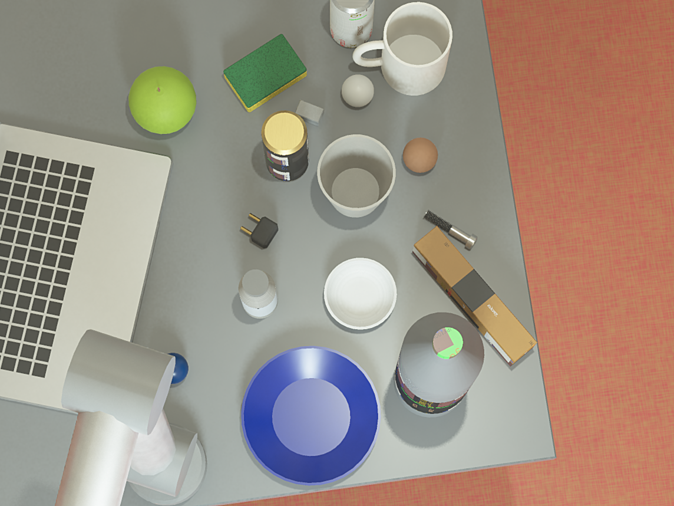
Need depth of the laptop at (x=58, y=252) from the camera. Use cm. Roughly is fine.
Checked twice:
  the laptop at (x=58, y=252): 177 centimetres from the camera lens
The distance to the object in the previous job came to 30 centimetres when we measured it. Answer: 177 centimetres
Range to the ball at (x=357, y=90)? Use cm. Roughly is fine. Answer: 178 centimetres
